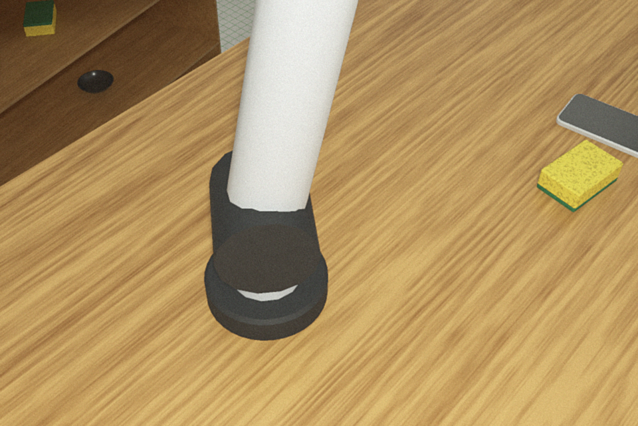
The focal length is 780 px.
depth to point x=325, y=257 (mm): 874
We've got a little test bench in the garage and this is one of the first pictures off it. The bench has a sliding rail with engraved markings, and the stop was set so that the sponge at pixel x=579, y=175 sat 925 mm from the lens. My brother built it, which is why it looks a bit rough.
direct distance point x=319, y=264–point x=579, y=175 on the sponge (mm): 339
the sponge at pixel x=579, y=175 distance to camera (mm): 925
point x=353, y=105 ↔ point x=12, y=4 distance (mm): 1016
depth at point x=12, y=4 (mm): 1710
